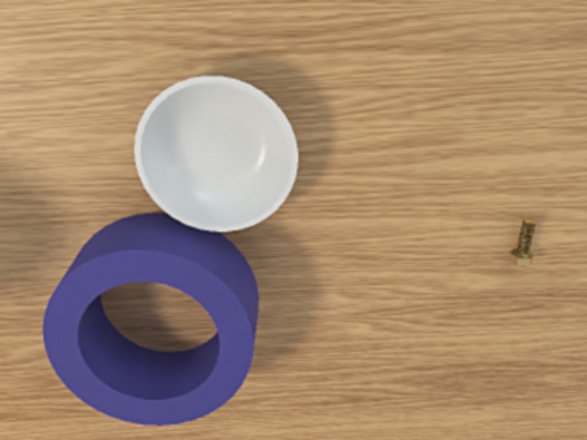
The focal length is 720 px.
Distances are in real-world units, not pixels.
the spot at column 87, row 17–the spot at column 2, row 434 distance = 27.9 cm
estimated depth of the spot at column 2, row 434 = 48 cm
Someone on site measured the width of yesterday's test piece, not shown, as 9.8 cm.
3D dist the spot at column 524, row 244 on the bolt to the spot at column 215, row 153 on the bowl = 18.1 cm
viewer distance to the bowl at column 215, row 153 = 39.5 cm
